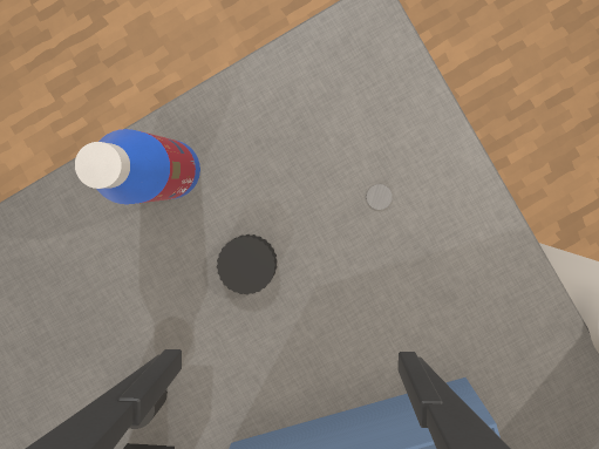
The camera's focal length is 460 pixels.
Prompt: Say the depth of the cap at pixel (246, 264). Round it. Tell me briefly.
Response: Depth: 16 in.

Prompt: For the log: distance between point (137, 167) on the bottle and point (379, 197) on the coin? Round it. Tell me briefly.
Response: Approximately 8 in.

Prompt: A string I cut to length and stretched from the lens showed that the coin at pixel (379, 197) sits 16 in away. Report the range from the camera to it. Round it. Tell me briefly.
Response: It's 16 in away.

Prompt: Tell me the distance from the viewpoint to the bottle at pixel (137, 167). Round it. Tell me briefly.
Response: It's 12 in away.

